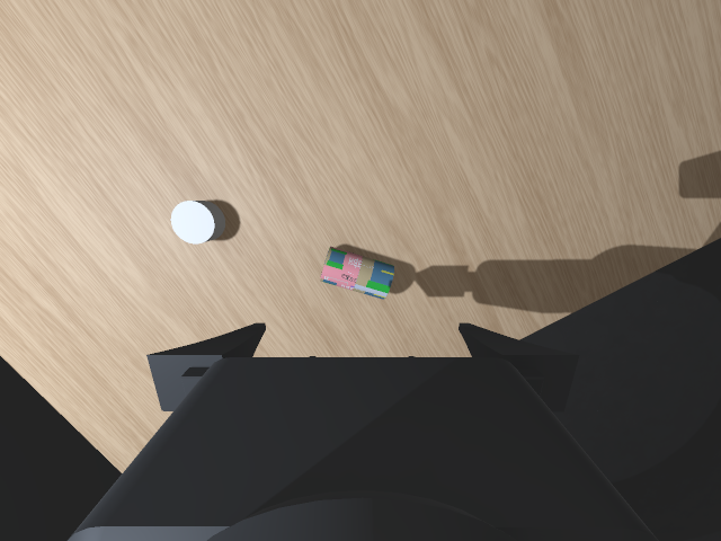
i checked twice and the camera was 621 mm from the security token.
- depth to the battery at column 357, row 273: 240 mm
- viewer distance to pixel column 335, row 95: 235 mm
